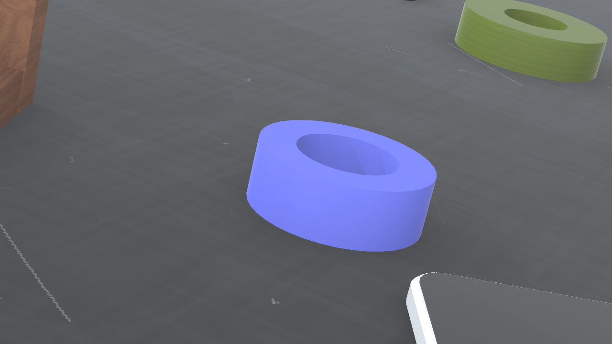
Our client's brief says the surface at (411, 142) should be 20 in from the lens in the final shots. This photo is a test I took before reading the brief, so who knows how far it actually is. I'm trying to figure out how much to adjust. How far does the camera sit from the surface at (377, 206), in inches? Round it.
15

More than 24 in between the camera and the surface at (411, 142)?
no

